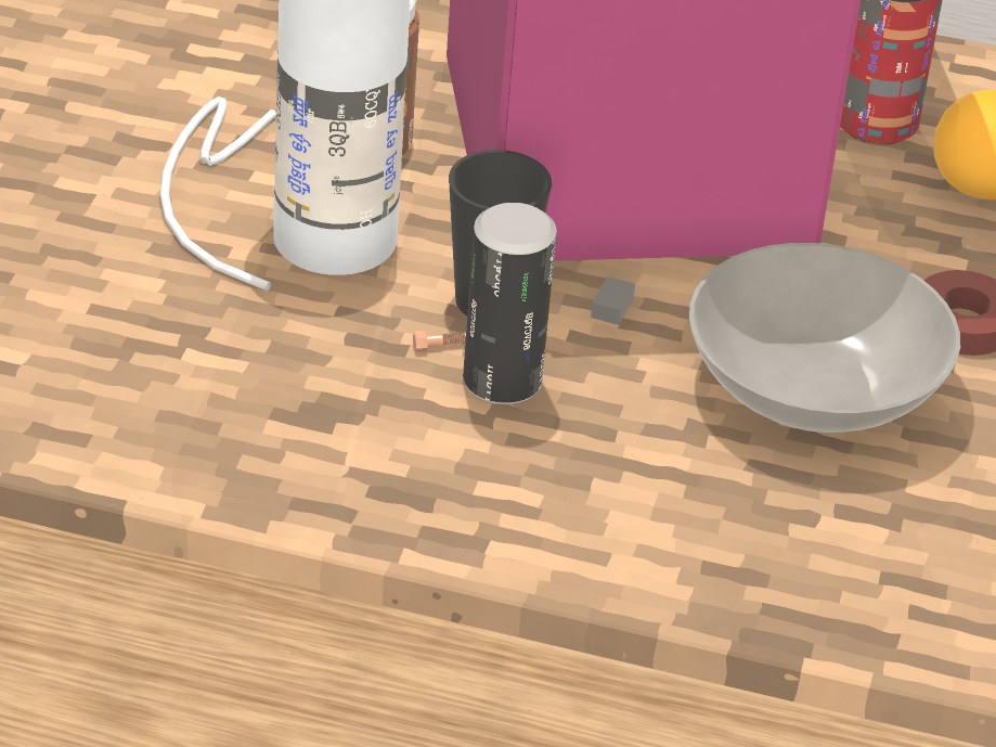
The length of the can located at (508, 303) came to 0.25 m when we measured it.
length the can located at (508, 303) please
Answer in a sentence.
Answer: The stated value is 0.25 m.
